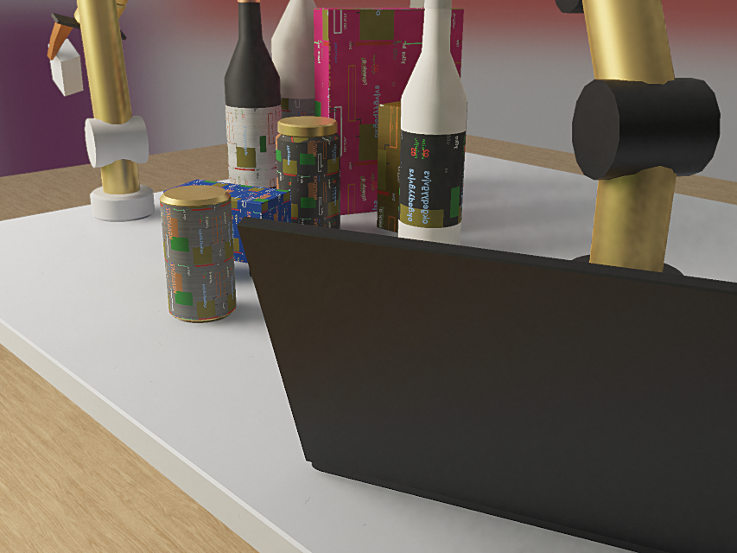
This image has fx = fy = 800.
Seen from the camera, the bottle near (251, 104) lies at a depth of 107 cm.
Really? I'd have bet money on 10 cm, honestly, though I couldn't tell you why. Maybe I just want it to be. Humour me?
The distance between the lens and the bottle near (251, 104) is 107 cm.
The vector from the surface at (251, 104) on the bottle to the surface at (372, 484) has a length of 68 cm.
